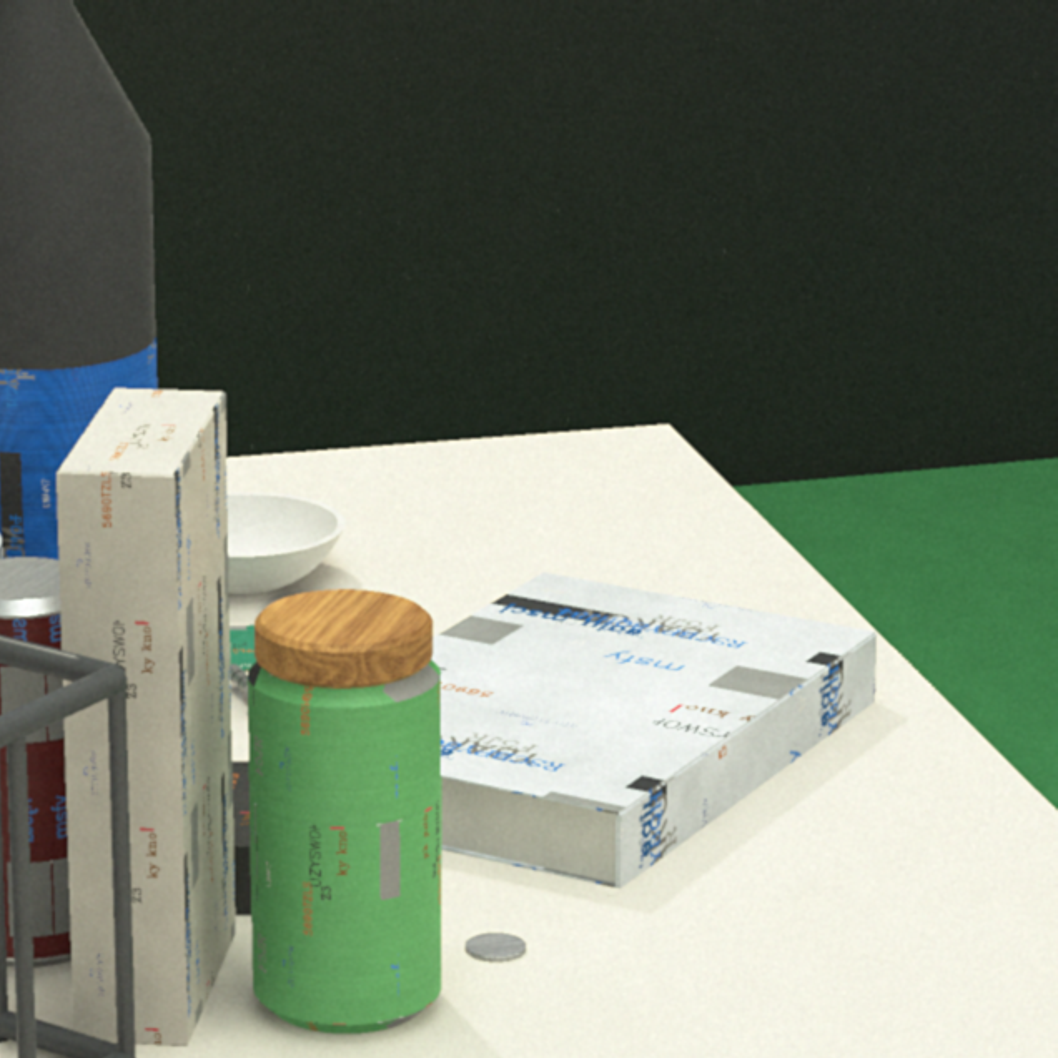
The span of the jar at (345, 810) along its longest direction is 0.15 m.
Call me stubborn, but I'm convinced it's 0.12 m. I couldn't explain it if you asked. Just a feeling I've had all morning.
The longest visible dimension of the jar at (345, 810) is 0.15 m.
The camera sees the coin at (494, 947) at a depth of 1.53 m.
